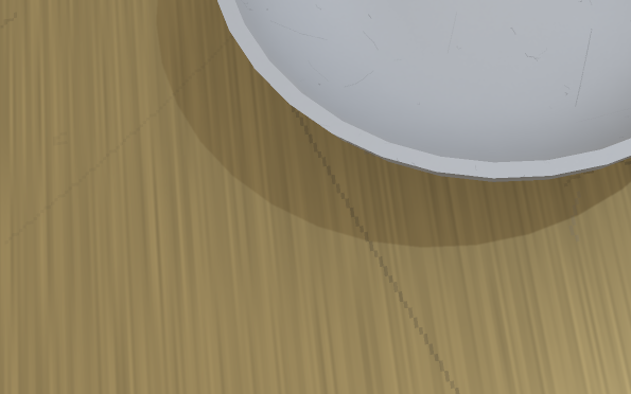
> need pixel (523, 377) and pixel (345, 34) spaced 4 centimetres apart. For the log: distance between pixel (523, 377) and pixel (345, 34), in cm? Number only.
7.6
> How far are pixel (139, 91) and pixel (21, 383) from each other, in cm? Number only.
6.2
